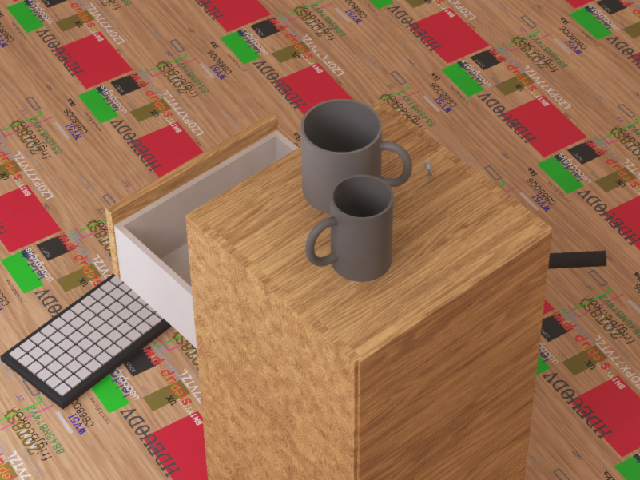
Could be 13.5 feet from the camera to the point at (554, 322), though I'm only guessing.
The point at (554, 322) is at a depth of 9 feet.
